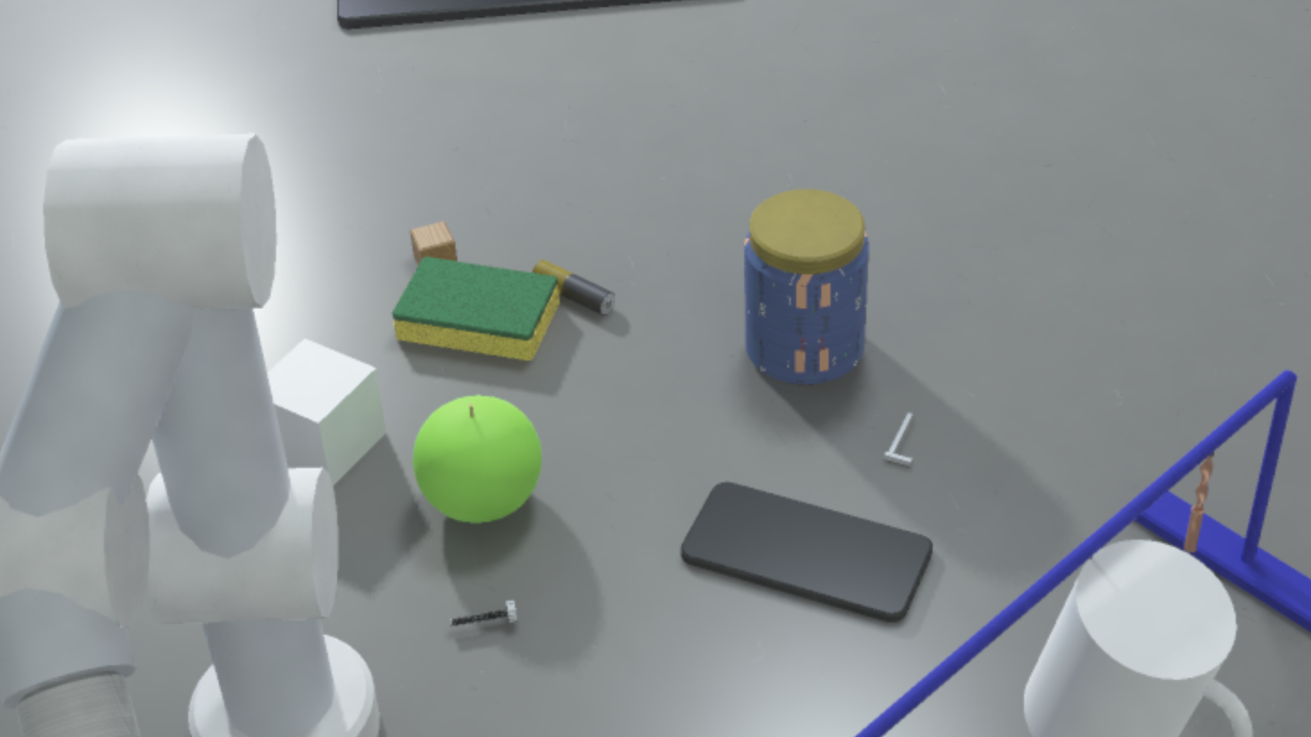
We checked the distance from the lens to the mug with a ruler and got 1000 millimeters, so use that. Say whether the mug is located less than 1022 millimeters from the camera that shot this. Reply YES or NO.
YES

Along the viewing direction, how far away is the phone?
1238 millimeters

